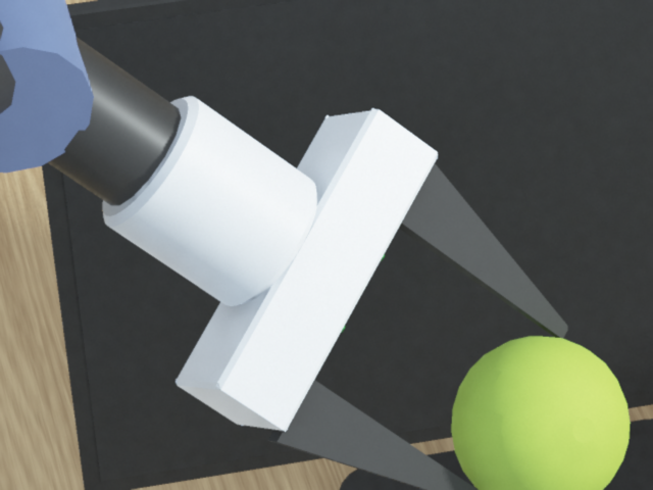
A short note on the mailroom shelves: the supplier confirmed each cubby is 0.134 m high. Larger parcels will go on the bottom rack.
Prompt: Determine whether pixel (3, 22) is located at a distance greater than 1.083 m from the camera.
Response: no

